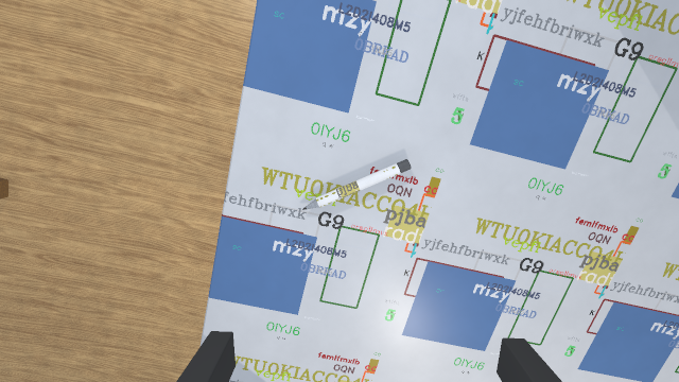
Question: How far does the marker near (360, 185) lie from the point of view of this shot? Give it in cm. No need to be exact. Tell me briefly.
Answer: I'd estimate 37 cm.

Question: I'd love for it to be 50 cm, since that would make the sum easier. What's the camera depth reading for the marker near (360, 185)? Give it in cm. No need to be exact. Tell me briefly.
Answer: About 37 cm.

